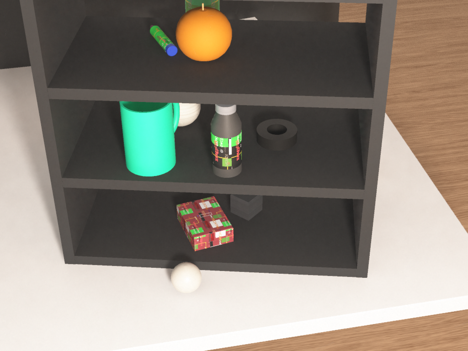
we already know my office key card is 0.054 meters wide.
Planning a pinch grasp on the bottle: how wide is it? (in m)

Roughly 0.04 meters.

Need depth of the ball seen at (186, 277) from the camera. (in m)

Roughly 1.26 meters.

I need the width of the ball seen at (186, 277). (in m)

Roughly 0.05 meters.

